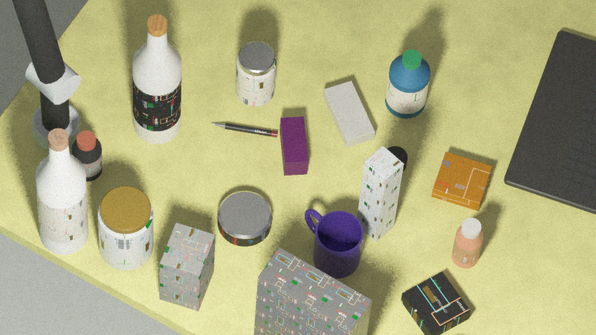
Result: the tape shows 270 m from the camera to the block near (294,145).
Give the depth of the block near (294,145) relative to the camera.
I think there's been a mix-up: it looks like 4.21 m, not 270 m.
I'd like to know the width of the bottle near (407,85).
0.06 m
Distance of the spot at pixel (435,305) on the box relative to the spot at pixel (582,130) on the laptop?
0.41 m
